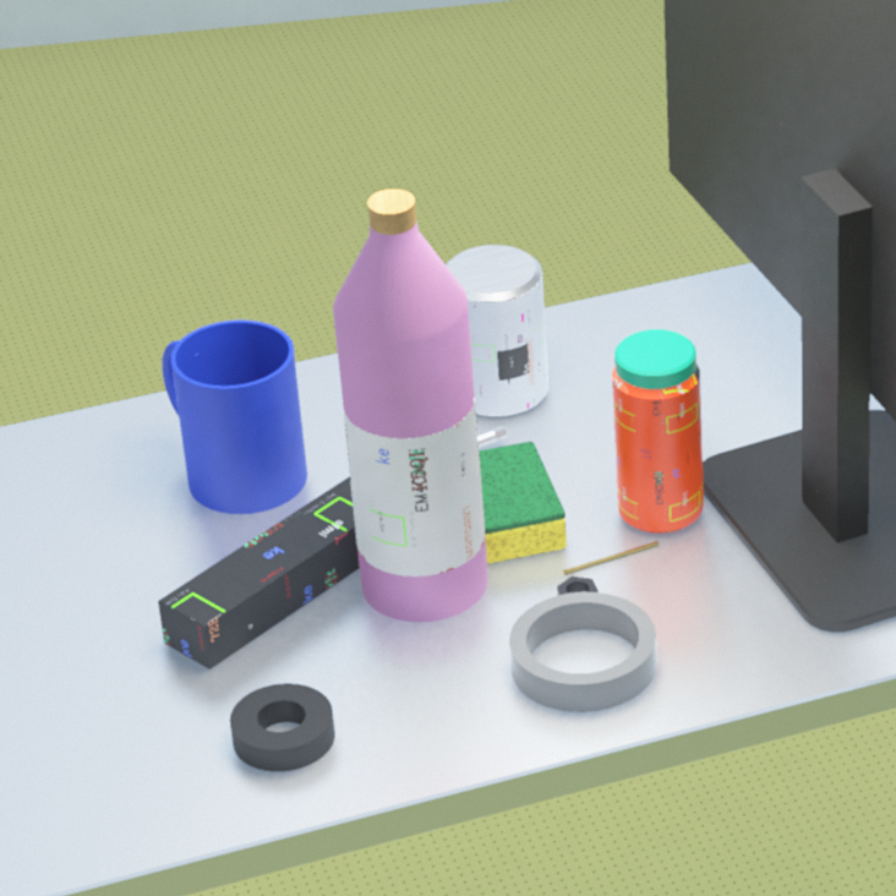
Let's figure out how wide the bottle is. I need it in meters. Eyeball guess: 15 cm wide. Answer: Approximately 0.09 m.
